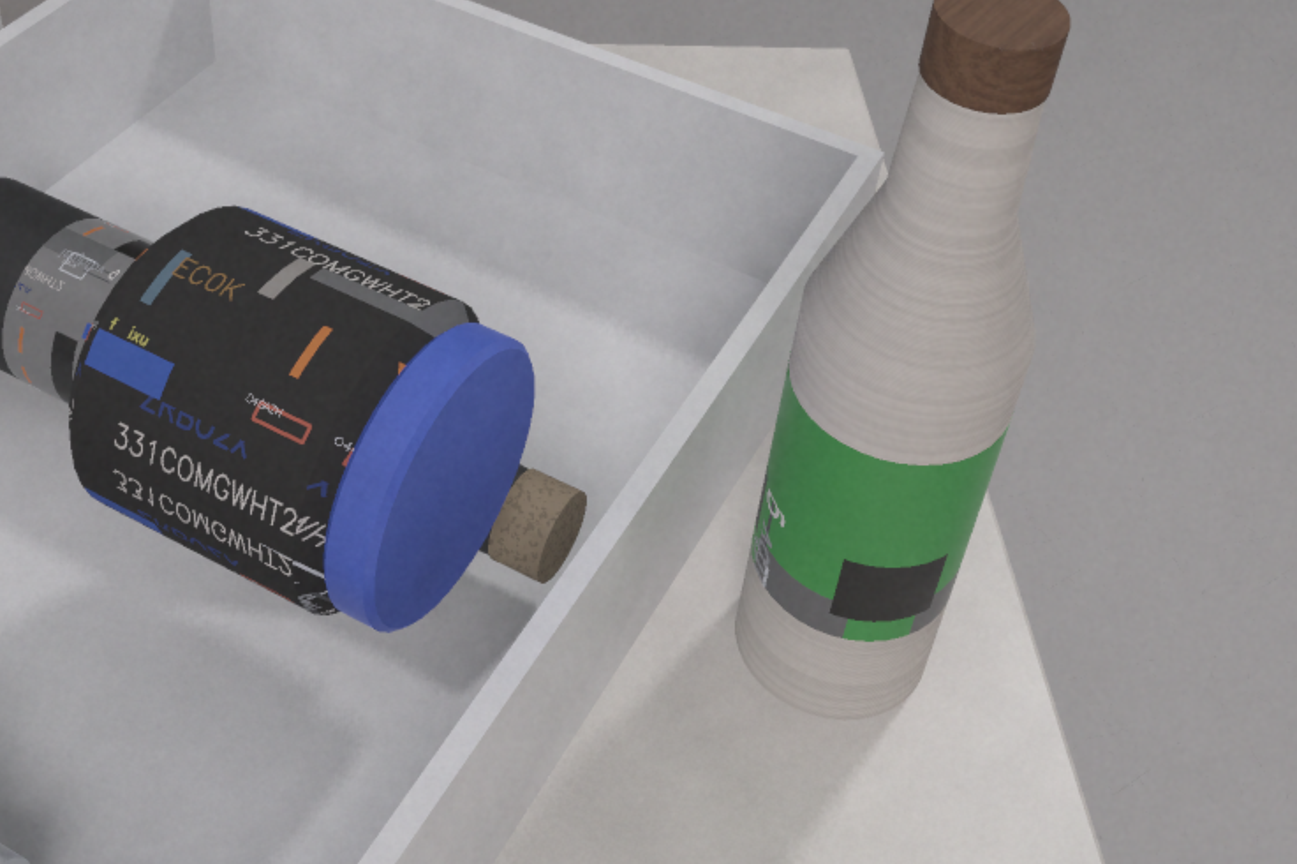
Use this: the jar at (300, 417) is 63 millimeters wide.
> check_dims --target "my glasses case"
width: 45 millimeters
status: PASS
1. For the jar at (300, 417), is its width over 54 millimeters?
yes
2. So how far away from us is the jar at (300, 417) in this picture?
296 millimeters
